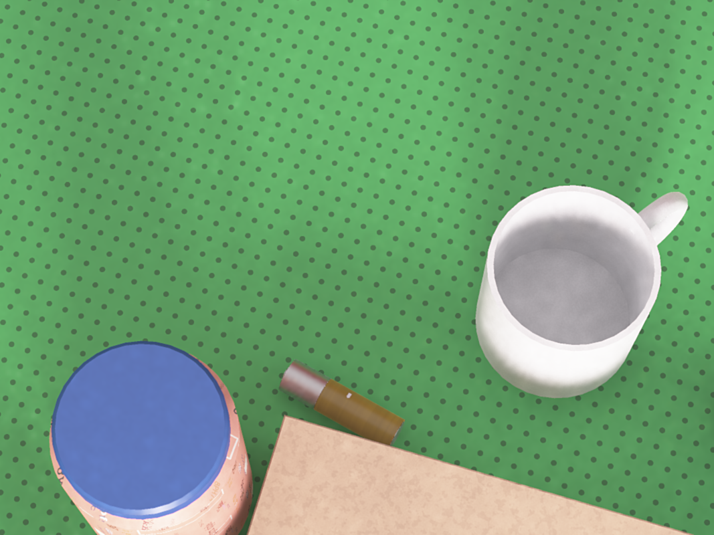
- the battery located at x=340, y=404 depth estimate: 101.2 cm
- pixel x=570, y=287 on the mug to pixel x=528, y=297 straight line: 2.3 cm
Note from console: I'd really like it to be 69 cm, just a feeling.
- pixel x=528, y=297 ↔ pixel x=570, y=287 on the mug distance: 2.3 cm
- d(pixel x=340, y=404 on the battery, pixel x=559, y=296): 13.1 cm
